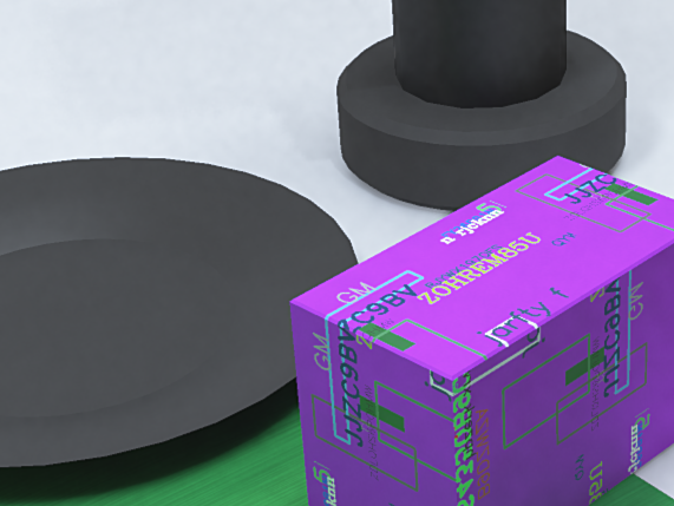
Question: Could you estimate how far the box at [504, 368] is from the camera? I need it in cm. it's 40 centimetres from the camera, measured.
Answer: 40 centimetres

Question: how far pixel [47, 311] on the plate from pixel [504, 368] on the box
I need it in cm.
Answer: approximately 17.6 centimetres

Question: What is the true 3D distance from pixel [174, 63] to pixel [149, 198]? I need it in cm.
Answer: approximately 12.2 centimetres

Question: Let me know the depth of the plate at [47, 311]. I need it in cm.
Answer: approximately 53.2 centimetres

